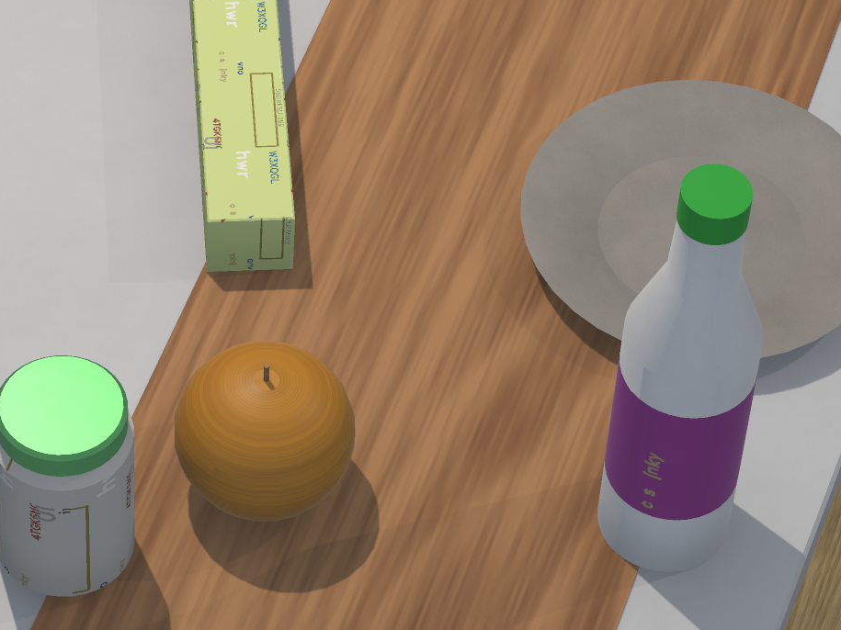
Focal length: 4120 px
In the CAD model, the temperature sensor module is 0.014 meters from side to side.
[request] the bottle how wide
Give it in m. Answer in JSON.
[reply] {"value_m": 0.06}
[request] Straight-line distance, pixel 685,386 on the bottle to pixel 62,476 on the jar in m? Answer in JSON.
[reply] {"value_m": 0.27}
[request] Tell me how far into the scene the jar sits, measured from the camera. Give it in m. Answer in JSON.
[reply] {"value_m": 1.78}
